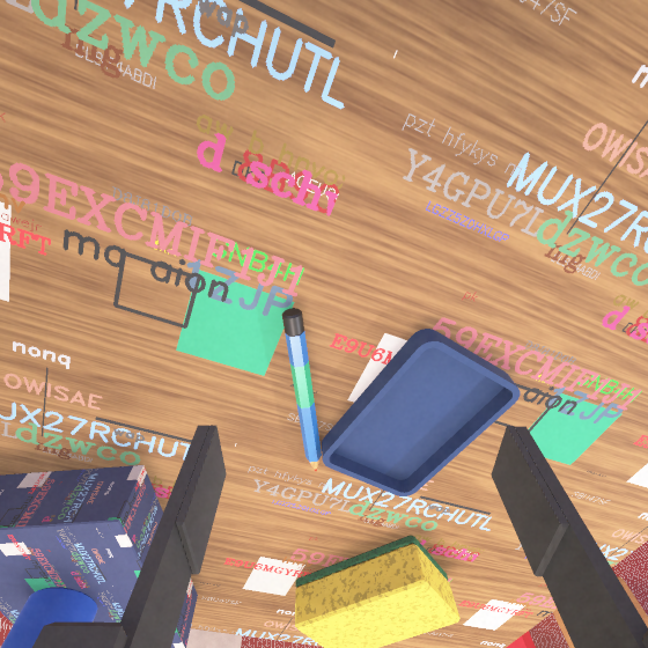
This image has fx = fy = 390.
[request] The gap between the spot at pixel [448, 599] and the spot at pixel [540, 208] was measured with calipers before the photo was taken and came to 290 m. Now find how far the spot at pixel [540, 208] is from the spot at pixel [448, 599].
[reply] Roughly 291 mm. The 290 m figure must have the wrong number or unit.
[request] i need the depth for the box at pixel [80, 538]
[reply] 224 mm
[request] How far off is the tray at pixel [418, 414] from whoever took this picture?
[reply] 236 mm
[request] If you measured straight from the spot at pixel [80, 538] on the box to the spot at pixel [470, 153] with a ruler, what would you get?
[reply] 289 mm
